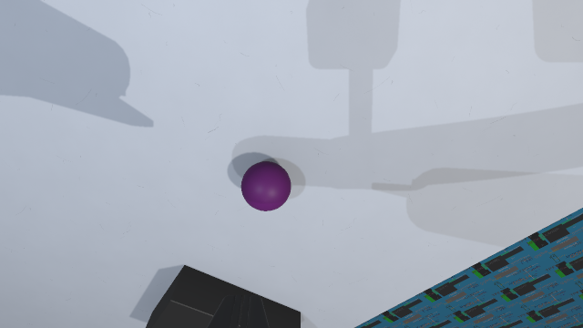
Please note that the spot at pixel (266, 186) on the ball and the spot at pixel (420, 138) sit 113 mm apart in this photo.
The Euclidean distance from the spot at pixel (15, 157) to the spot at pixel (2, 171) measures 22 mm.
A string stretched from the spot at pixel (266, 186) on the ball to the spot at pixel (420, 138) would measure 113 mm.
